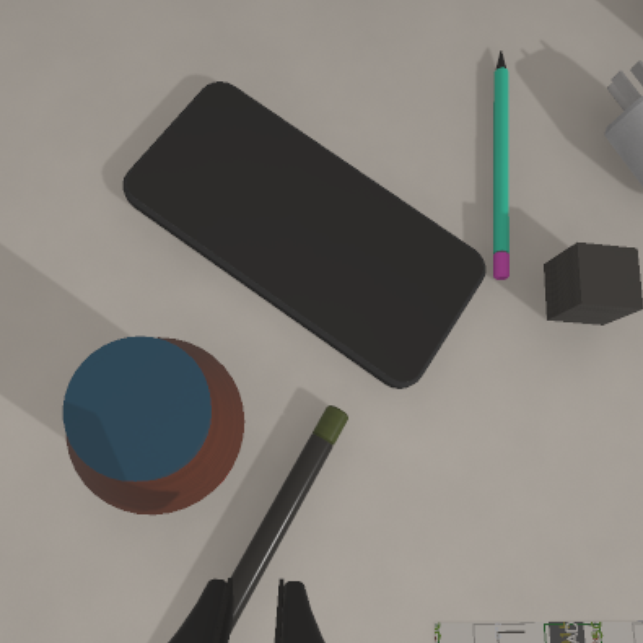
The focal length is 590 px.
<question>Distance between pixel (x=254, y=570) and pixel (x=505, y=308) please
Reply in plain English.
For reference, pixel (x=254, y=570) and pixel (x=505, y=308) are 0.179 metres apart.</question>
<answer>In the real scene, pixel (x=254, y=570) and pixel (x=505, y=308) are separated by 0.179 metres, point to point.</answer>
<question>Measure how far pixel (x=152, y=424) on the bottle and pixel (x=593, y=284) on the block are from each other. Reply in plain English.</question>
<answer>Straight-line distance, pixel (x=152, y=424) on the bottle to pixel (x=593, y=284) on the block: 0.232 metres.</answer>
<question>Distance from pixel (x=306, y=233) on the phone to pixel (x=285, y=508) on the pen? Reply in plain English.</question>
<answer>The straight-line distance between pixel (x=285, y=508) on the pen and pixel (x=306, y=233) on the phone is 0.132 metres.</answer>
